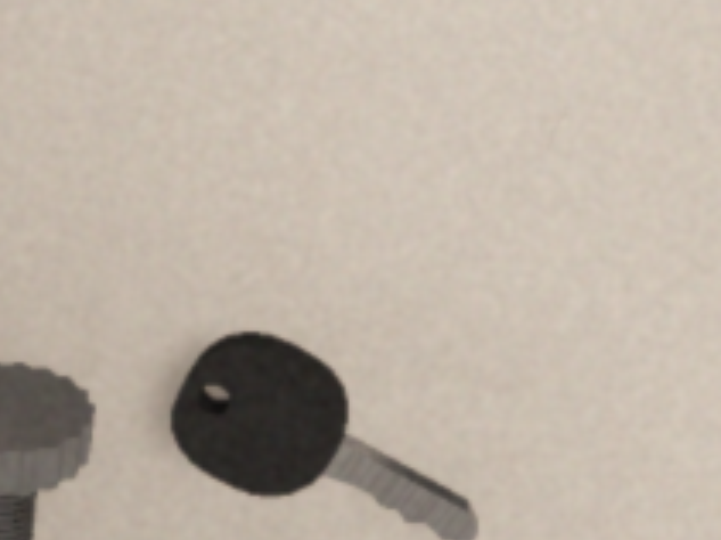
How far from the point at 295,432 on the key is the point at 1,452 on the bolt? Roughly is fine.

0.03 m.

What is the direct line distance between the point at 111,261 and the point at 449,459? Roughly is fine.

0.05 m.

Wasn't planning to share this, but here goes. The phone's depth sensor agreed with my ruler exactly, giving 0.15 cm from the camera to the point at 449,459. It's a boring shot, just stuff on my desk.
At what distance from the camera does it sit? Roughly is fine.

I think there's been a mix-up: it looks like 0.15 m, not 0.15 cm.

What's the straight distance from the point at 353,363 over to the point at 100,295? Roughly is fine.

0.03 m.

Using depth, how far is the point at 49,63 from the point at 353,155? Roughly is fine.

0.03 m.

